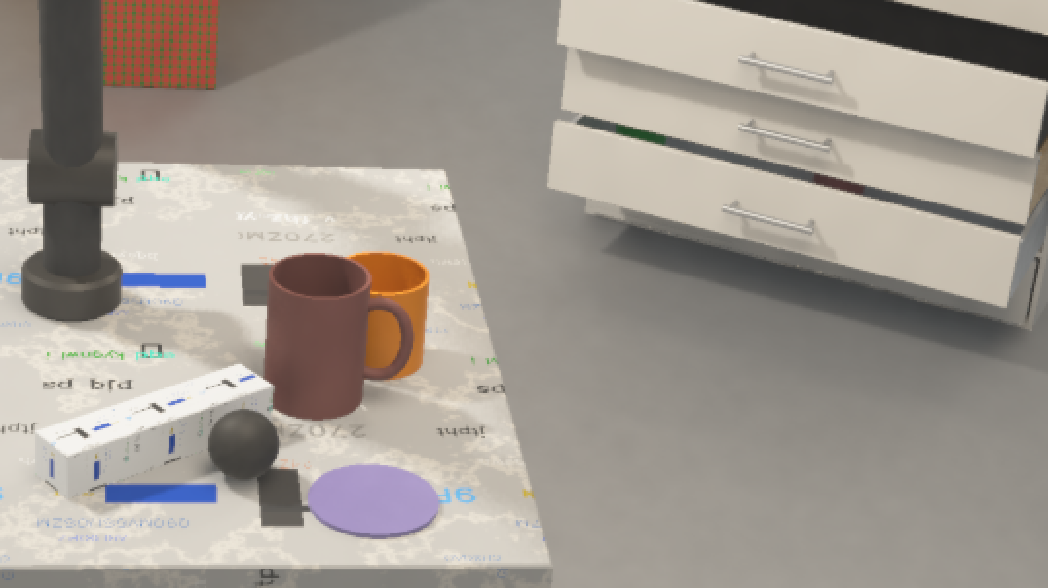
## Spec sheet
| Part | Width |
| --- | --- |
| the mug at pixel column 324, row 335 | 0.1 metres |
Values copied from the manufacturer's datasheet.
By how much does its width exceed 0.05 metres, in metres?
0.05 metres
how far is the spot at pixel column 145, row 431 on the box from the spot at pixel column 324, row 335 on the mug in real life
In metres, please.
0.14 metres
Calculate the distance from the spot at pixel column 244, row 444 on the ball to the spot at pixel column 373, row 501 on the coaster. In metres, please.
0.09 metres
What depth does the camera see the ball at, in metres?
1.52 metres
